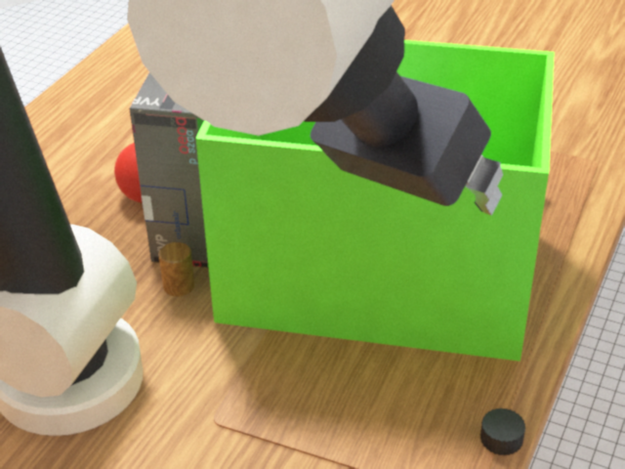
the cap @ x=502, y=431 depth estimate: 37 inches
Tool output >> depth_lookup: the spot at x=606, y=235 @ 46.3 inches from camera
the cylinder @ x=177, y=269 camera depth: 42.8 inches
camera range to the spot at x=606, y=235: 46.3 inches
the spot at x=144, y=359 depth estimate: 41.1 inches
